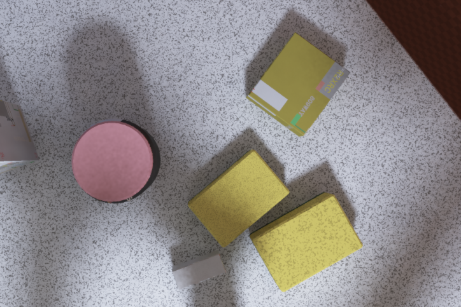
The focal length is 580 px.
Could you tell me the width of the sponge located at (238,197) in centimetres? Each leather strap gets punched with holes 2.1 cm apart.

6.2 cm

